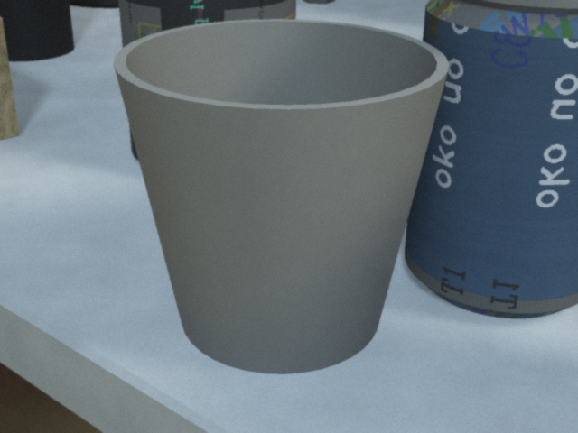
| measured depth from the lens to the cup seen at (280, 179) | 18 centimeters |
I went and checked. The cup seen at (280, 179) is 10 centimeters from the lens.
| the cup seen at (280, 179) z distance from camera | 10 centimeters |
